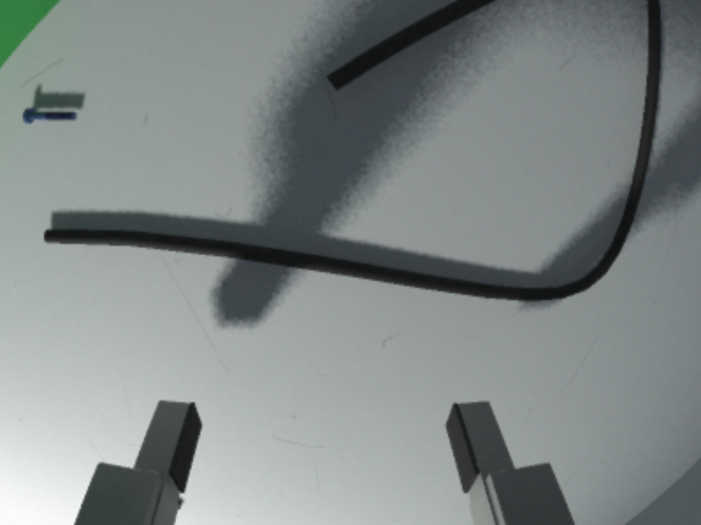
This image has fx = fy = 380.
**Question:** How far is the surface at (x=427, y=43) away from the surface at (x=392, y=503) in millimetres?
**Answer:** 264

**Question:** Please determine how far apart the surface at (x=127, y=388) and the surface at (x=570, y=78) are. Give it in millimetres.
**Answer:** 227

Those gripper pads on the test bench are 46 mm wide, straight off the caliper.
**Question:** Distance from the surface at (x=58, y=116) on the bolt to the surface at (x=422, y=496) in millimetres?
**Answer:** 287

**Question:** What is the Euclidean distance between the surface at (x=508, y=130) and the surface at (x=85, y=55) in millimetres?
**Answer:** 141

